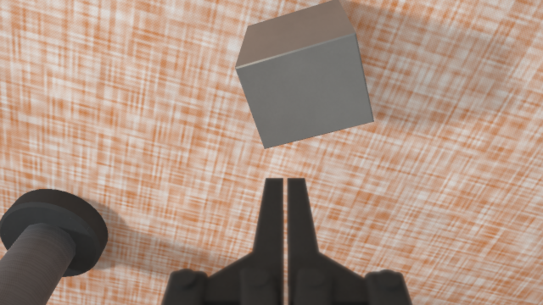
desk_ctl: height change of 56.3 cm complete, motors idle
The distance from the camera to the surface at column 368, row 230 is 39 cm.
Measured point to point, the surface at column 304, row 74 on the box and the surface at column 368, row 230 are 21.4 cm apart.
